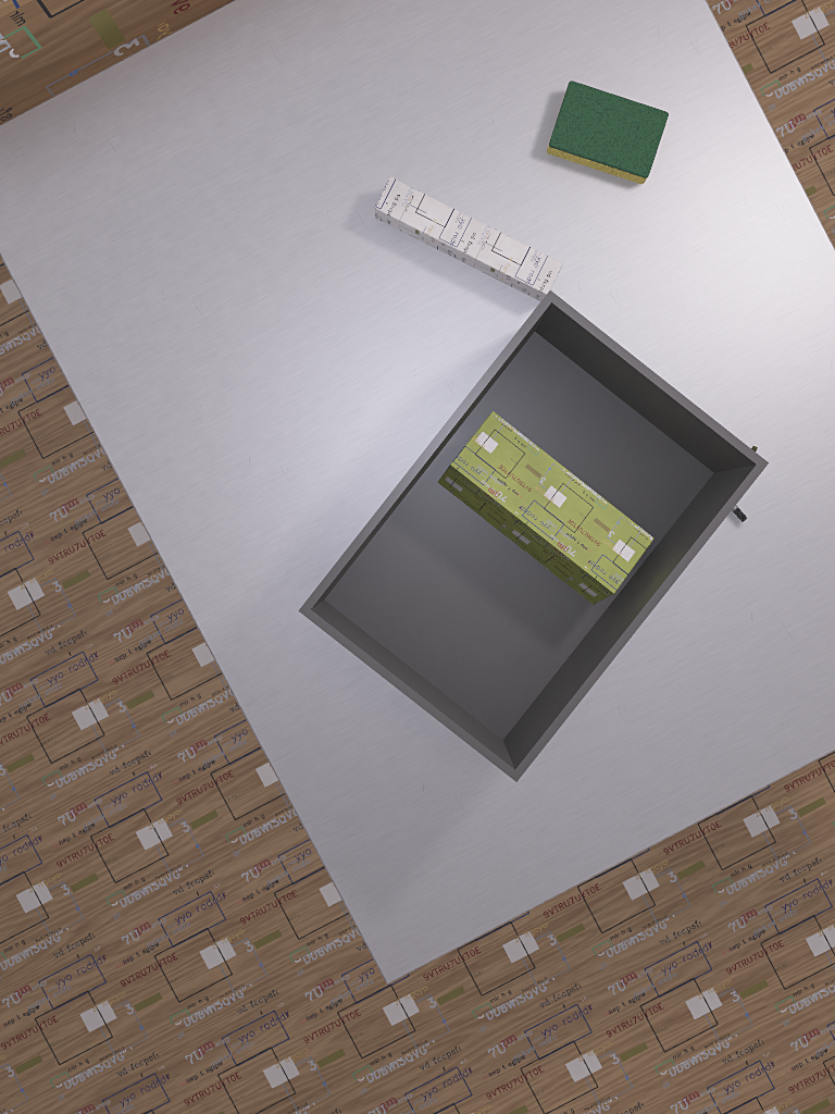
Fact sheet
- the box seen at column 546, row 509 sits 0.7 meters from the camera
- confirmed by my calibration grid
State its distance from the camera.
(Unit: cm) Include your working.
Distance ≈ 70.0 cm, as given
No estimate is needed, so the answer is 70.0 cm.
